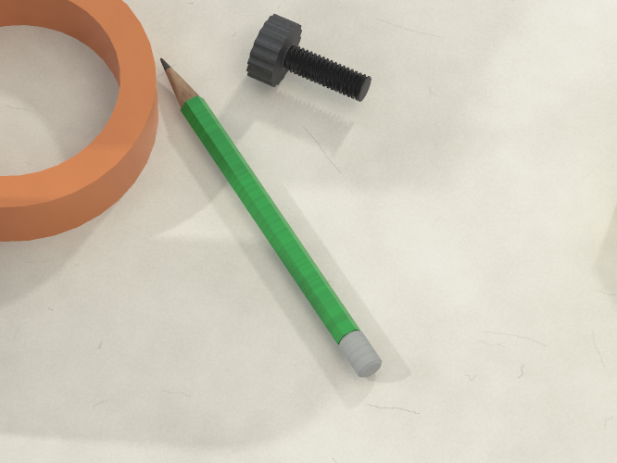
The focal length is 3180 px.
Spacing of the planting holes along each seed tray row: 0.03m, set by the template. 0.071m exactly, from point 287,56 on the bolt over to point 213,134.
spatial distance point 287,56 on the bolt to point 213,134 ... 0.071m
